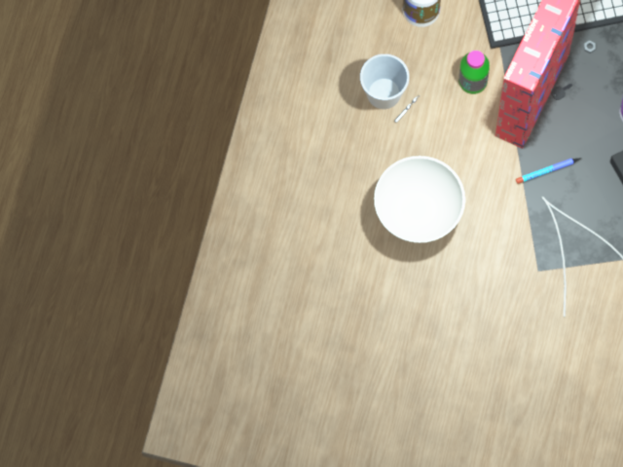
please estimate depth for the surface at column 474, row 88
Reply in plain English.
Its depth is about 5.03 metres.
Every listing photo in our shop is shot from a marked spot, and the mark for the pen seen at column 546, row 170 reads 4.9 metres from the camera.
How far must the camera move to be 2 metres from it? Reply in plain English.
Going by the figure you gave, it's 2.9 metres.
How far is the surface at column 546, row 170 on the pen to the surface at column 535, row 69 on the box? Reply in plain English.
It comes to 0.3 metres.
